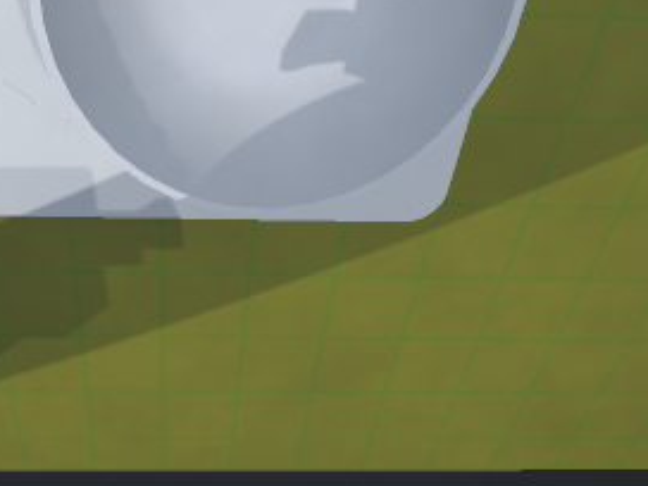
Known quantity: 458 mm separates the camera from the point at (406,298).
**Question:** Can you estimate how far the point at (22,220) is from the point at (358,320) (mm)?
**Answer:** 228 mm

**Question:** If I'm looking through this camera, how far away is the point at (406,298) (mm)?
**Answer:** 458 mm

